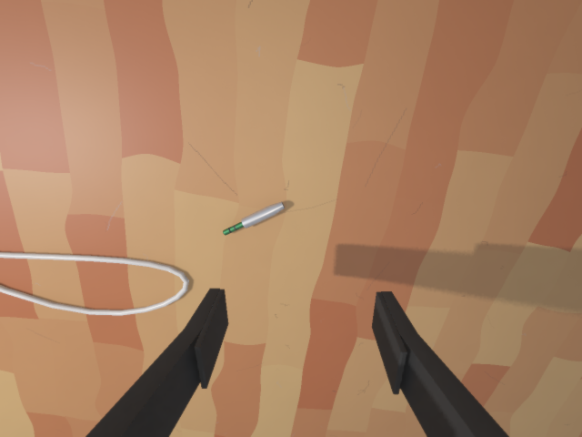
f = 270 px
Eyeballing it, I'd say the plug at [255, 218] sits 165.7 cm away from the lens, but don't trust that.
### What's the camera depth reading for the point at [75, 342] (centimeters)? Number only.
19.9

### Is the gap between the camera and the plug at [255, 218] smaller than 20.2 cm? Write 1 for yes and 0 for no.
1

